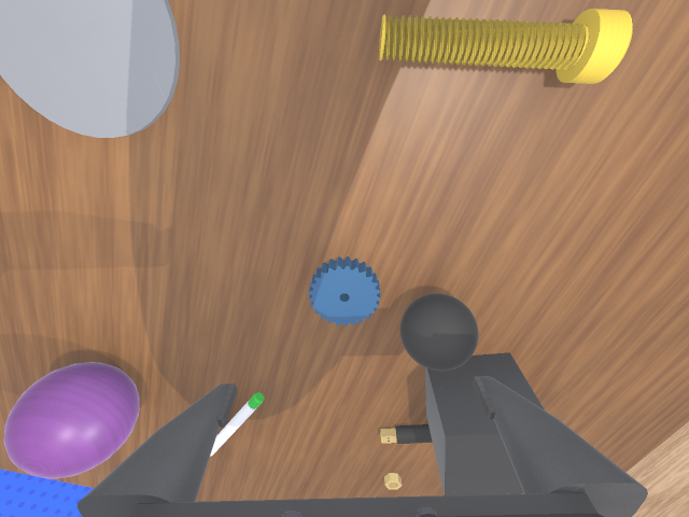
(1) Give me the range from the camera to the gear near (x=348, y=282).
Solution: The gear near (x=348, y=282) sits about 183 millimeters away.
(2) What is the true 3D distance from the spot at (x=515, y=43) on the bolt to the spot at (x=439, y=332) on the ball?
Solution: They're about 128 millimeters apart.
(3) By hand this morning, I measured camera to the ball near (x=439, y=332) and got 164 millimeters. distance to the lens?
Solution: You said it's 164 millimeters.
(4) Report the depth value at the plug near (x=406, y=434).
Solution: 244 millimeters from the camera.
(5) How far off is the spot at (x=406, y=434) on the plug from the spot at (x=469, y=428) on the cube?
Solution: Straight line: 85 millimeters.
